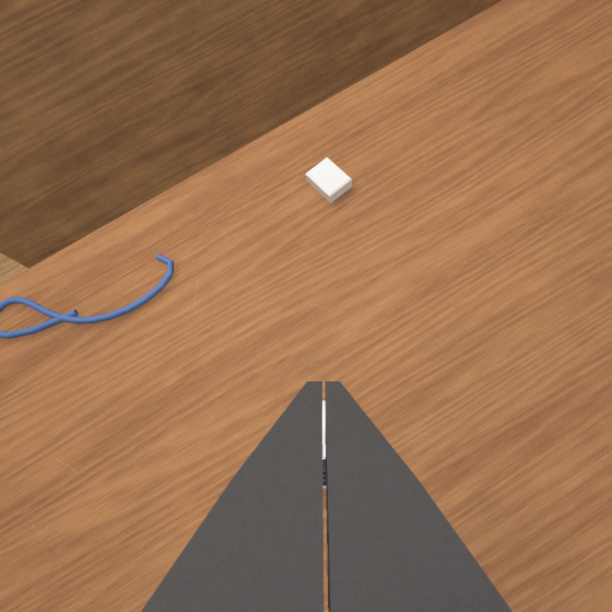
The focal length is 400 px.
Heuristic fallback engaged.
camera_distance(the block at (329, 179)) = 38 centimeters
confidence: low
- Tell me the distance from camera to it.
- The range from the camera to the block at (329, 179) is 31.9 centimeters.
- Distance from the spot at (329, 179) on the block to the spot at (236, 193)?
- The direct distance between the spot at (329, 179) on the block and the spot at (236, 193) works out to 8.1 centimeters.
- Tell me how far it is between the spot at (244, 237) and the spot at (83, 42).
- As the crow flies, the spot at (244, 237) to the spot at (83, 42) is 34.5 centimeters.
